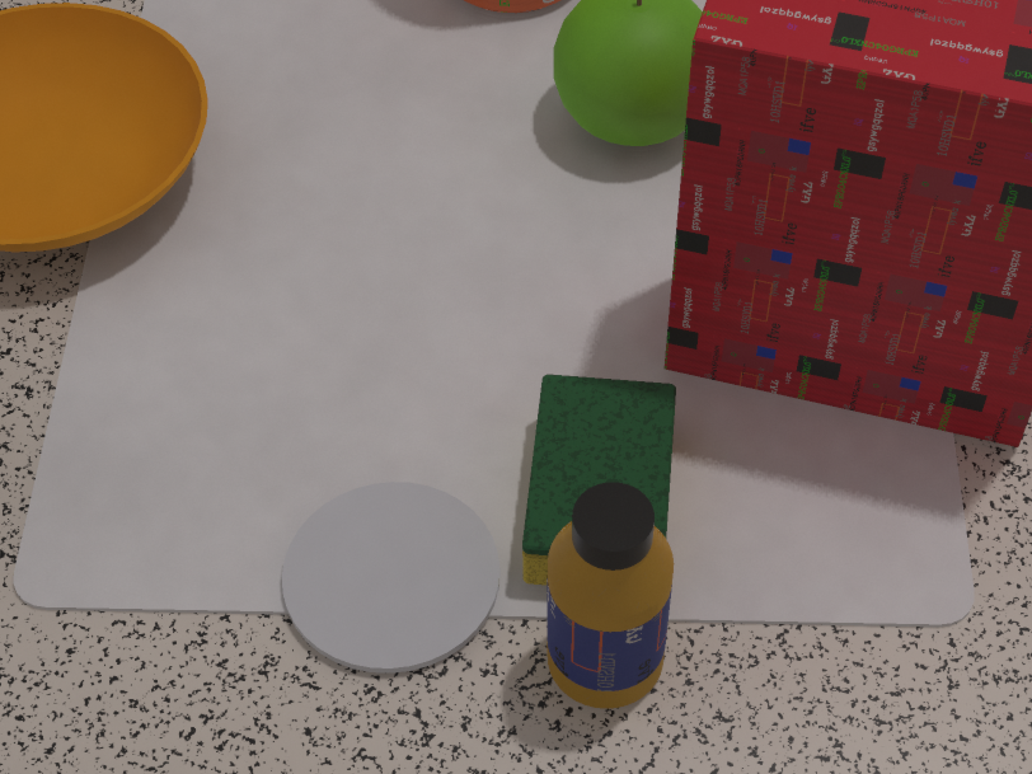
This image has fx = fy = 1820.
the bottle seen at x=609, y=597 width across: 4.5 cm.
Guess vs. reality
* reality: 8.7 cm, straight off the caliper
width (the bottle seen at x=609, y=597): 8.7 cm.
